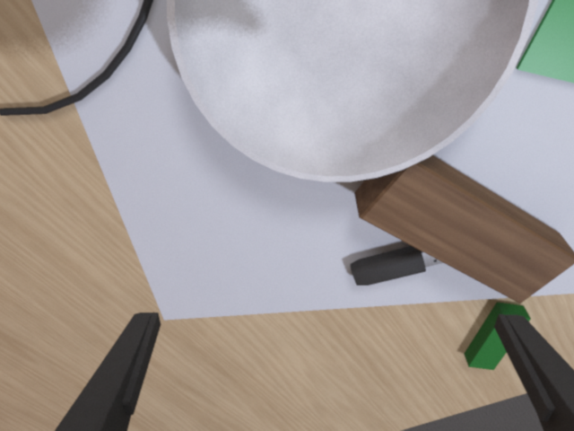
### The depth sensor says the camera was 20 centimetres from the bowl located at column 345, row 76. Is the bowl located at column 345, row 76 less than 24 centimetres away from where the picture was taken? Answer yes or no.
Yes

